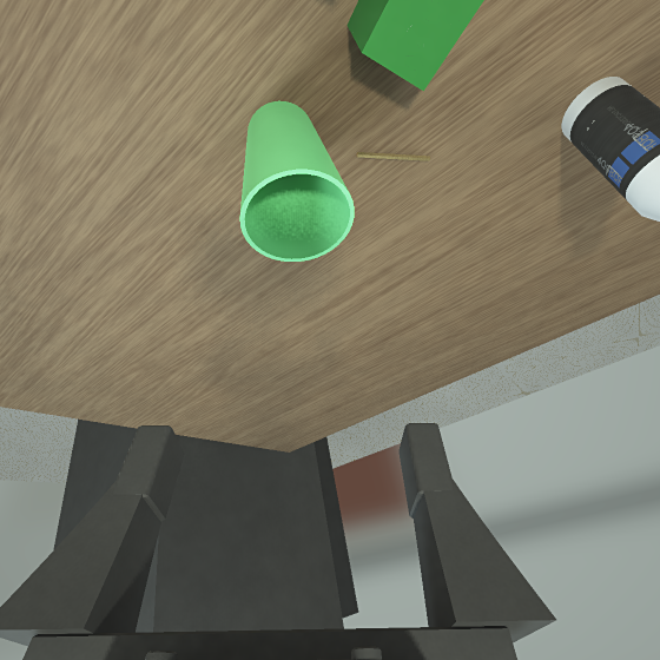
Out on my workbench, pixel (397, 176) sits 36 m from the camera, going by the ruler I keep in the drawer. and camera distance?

Roughly 35.7 cm. The 36 m figure must have the wrong number or unit.

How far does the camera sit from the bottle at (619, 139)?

29 cm

